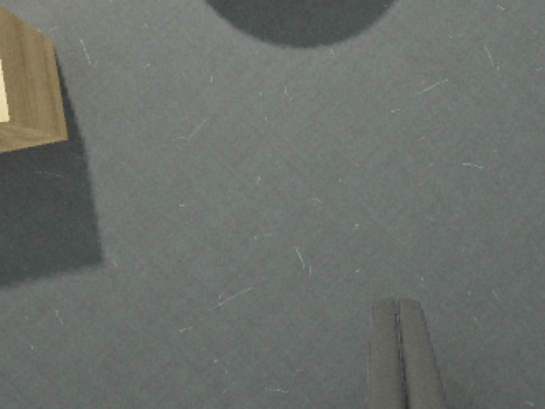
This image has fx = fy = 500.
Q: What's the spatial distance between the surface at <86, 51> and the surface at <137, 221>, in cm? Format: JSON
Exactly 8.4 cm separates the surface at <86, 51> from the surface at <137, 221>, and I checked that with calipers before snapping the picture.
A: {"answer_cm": 8.4}
